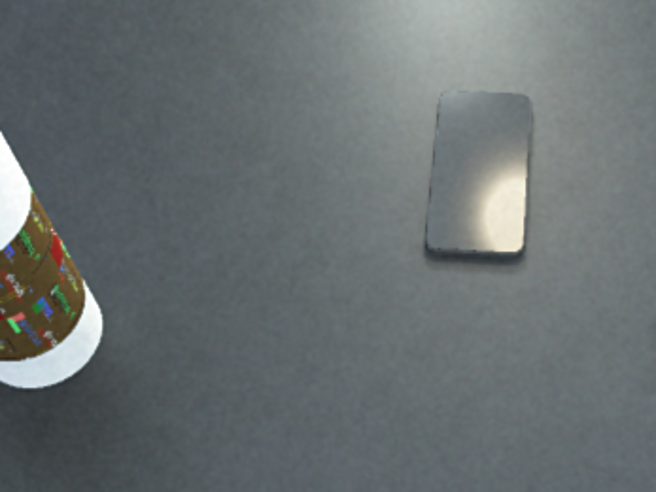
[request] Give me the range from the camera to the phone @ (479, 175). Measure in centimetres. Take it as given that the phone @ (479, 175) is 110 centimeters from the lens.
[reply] 110
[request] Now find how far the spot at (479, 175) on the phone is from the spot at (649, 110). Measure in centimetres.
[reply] 19.6
